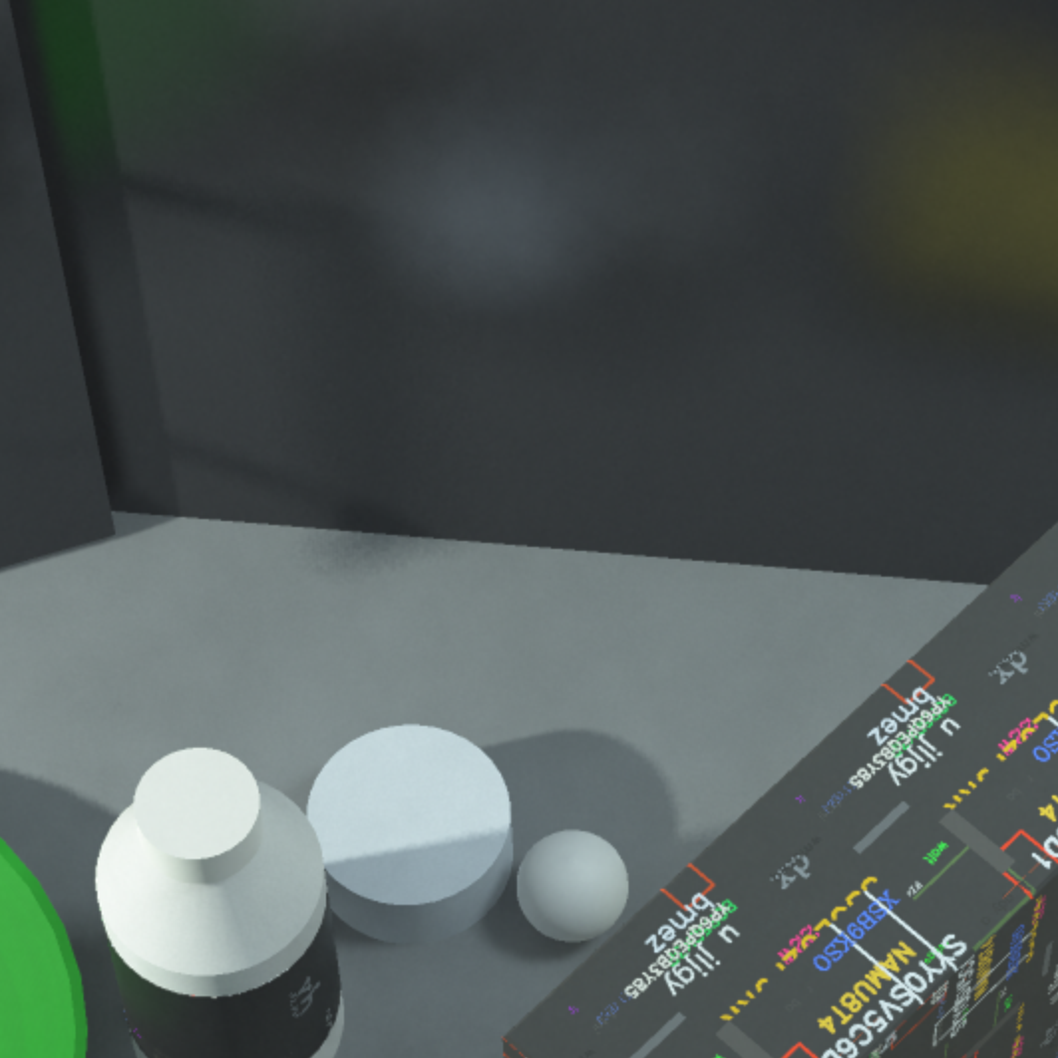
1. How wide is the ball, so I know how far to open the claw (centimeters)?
2.8 cm
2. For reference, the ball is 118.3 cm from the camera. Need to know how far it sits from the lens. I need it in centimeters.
118.3 cm
